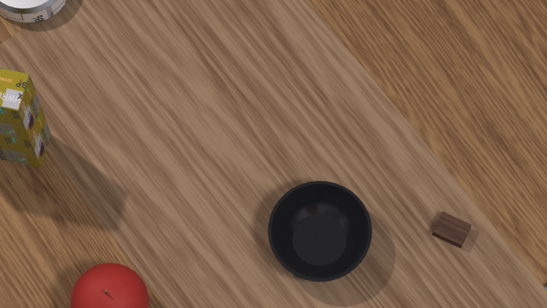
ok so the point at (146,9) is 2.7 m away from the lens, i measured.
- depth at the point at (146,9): 2.7 m
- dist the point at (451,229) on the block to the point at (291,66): 0.3 m
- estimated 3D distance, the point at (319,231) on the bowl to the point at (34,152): 0.4 m
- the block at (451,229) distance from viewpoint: 2.6 m
